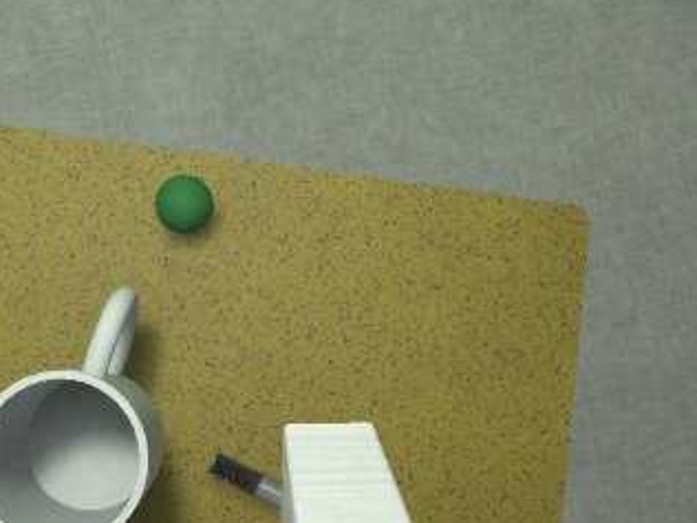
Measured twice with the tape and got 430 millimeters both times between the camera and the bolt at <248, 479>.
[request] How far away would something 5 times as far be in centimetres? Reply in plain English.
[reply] Going by the figure you gave, it's 215 centimetres.
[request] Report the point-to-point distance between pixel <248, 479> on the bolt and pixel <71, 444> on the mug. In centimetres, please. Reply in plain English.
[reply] I get 8.1 centimetres.
